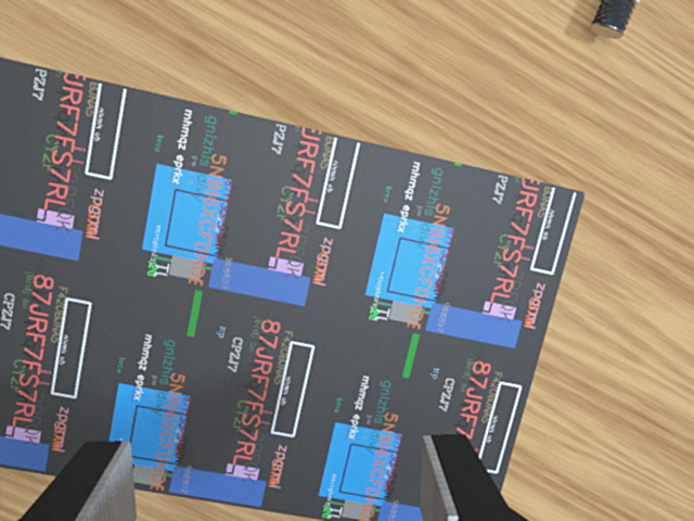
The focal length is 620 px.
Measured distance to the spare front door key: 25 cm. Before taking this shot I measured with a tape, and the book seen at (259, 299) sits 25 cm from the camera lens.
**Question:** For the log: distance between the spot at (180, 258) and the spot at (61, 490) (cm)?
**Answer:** 11.5

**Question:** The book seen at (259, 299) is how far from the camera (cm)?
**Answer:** 25

